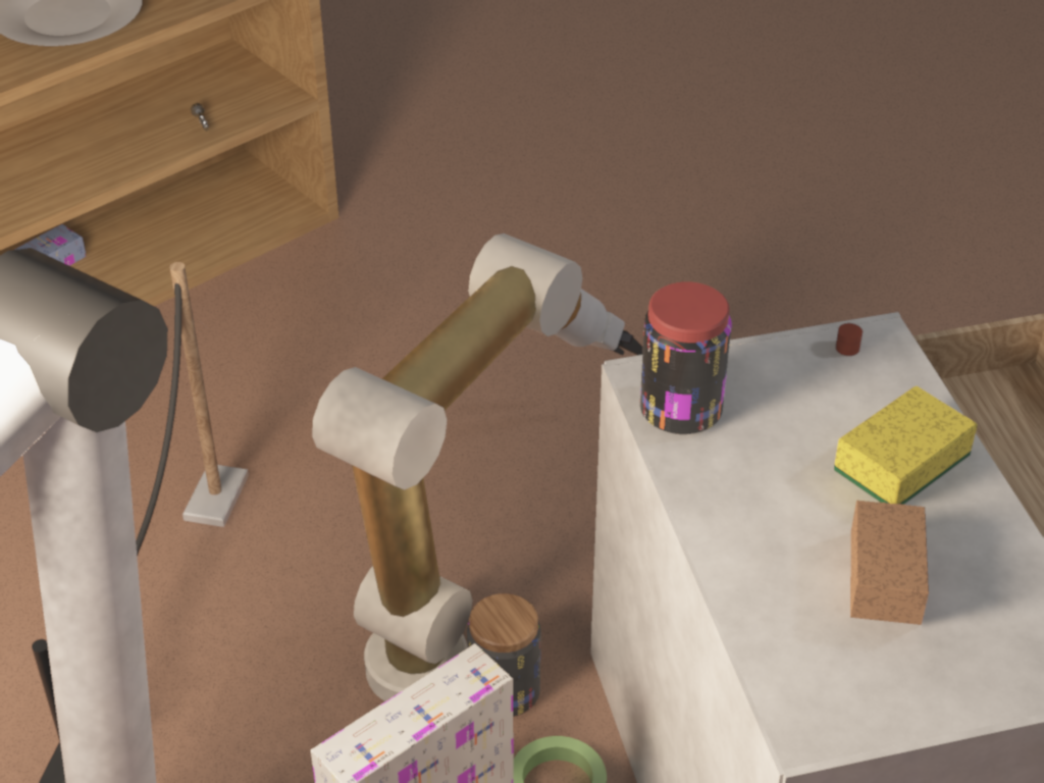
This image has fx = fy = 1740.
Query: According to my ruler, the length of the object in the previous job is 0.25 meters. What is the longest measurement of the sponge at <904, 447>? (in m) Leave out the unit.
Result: 0.12
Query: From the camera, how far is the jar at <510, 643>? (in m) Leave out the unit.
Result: 1.87
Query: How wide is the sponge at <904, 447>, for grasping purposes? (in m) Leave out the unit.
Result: 0.08
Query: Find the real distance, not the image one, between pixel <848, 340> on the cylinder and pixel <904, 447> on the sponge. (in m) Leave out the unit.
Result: 0.18
